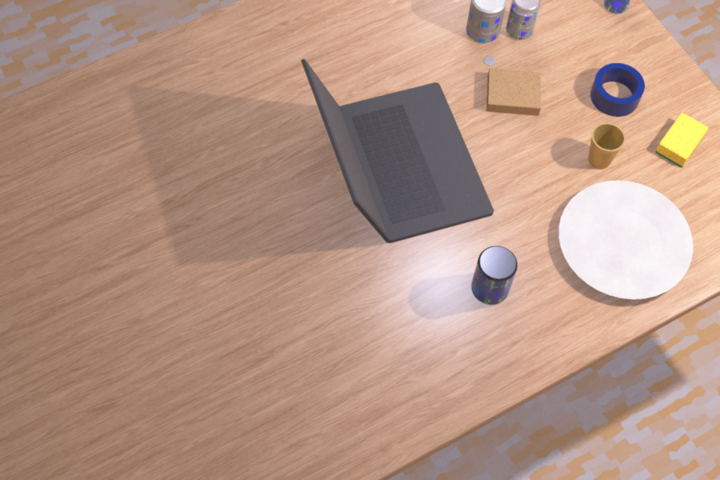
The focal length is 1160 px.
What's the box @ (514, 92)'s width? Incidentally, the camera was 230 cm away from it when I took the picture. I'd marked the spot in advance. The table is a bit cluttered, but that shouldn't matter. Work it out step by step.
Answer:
Distance from the camera ≈ 230.0 cm (from the question)
Edges: (487, 90), (540, 94)
Span in pixels = sqrt((540 - 487)^2 + (94 - 90)^2) = 53 px
Physical span = distance from the camera * span in pixels / focal length = 230.0 * 53 / 1160 = 10.5 cm
